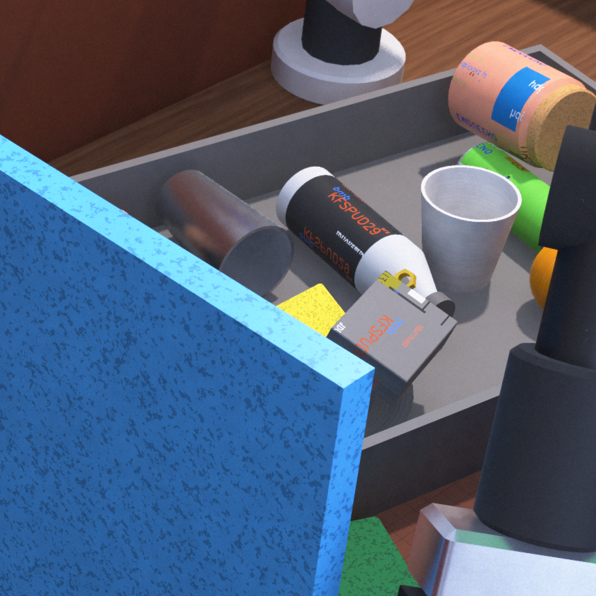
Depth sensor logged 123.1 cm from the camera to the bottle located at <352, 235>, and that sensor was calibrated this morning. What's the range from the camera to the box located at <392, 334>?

111.7 cm.

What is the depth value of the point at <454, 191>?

127.4 cm.

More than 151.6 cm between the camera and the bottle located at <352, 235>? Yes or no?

No.

